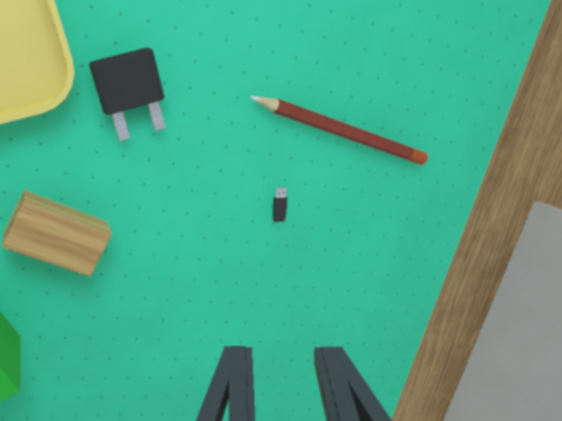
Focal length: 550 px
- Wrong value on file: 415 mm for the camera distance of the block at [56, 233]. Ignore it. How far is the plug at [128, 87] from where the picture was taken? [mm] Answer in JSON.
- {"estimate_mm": 305}
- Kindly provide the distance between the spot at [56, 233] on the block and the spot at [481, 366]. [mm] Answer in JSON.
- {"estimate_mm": 1573}
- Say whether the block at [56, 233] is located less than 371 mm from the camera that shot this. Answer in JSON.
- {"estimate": true}
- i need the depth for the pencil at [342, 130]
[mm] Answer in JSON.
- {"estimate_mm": 378}
